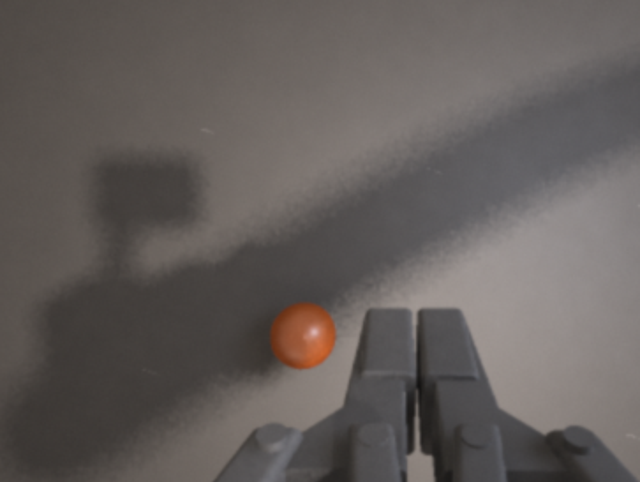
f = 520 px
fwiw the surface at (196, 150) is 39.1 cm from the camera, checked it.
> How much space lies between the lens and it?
39.1 cm
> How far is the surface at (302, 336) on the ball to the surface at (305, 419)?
7.2 cm
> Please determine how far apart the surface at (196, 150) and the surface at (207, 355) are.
14.5 cm
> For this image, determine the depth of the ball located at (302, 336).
33.3 cm
